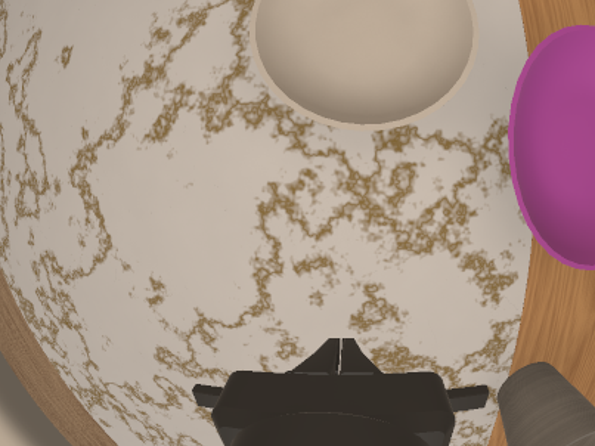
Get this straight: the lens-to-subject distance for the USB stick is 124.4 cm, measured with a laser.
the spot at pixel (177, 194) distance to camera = 18.3 cm
